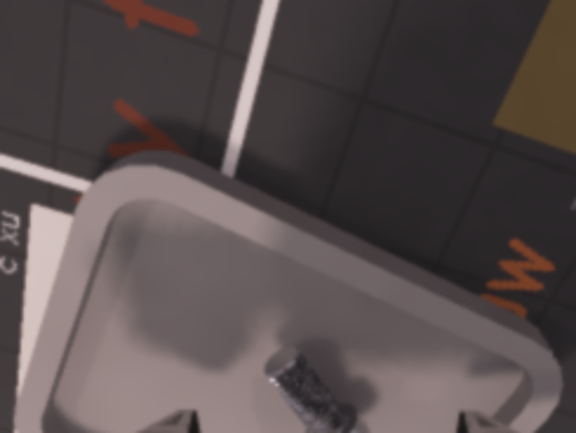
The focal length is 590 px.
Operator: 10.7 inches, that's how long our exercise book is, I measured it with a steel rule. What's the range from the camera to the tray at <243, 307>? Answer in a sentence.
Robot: The camera sees the tray at <243, 307> at a depth of 6.5 inches.
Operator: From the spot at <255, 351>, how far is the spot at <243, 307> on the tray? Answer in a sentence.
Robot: The straight-line distance between the spot at <243, 307> on the tray and the spot at <255, 351> is 0.6 inches.
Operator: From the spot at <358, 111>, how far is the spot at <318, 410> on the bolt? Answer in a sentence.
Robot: A straight line from the spot at <318, 410> on the bolt to the spot at <358, 111> would be 3.2 inches long.
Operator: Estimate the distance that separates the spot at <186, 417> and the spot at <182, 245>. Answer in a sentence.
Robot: The vector from the spot at <186, 417> to the spot at <182, 245> has a length of 1.8 inches.
